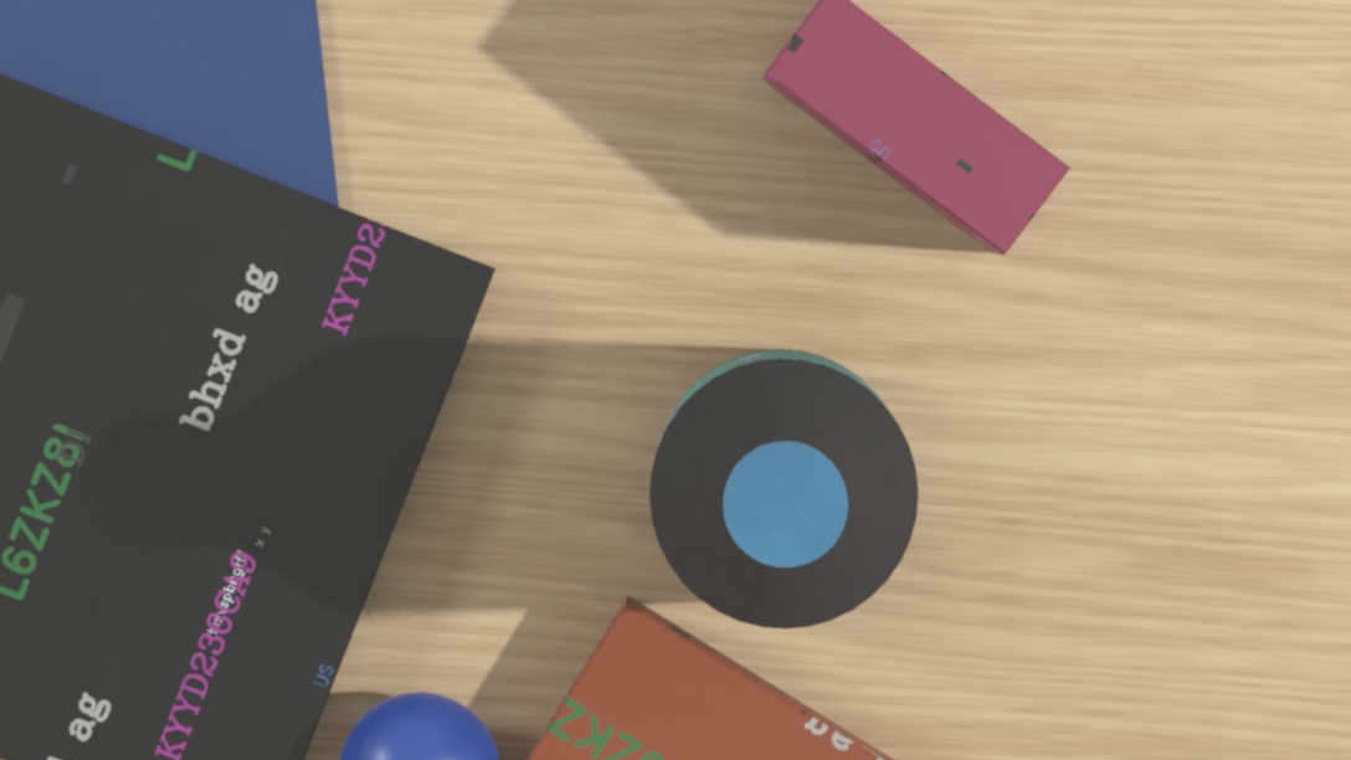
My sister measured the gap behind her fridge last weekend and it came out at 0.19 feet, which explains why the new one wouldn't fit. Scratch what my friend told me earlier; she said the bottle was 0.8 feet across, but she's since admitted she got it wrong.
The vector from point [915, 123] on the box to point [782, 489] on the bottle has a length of 0.4 feet.
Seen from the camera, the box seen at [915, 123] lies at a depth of 5.5 feet.
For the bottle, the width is 0.2 feet.
